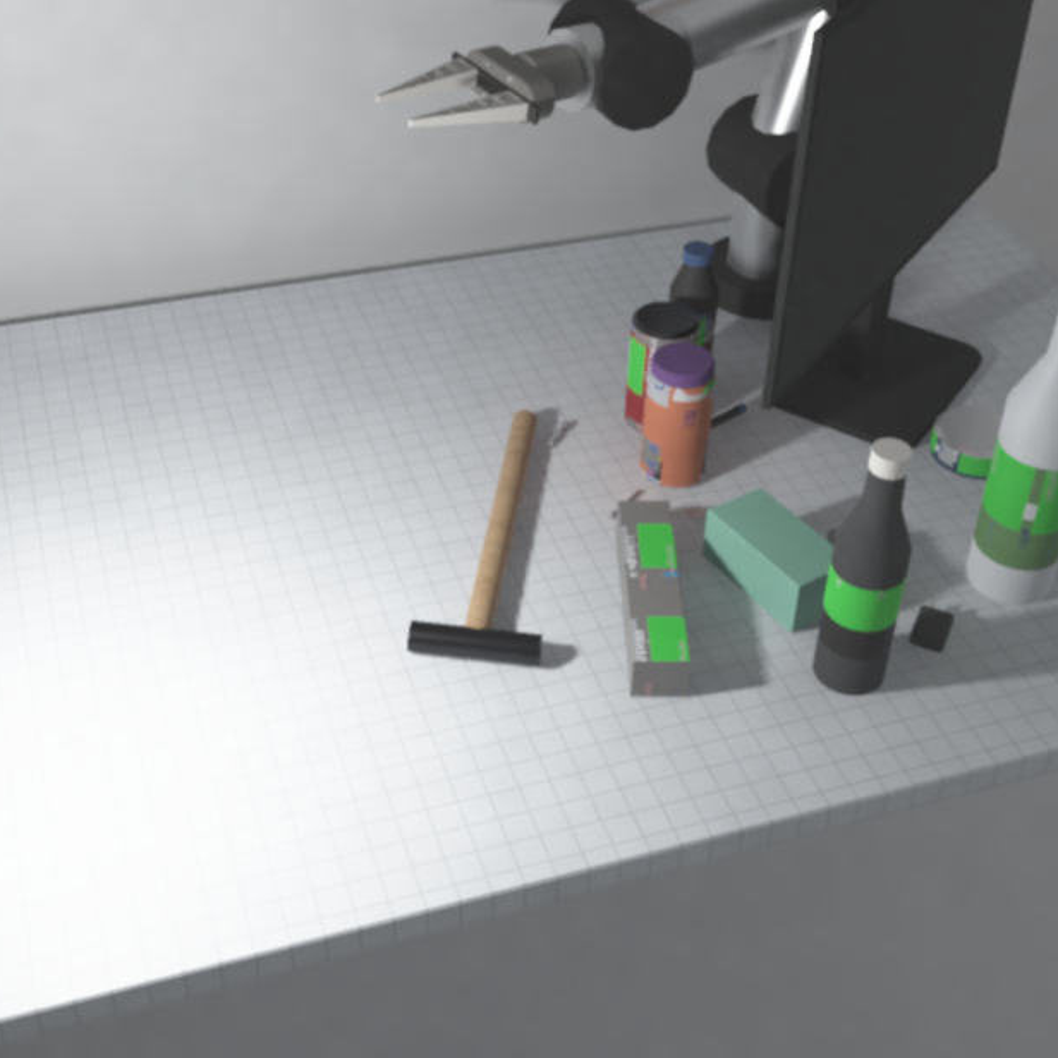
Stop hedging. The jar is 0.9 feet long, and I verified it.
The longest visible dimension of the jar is 0.9 feet.
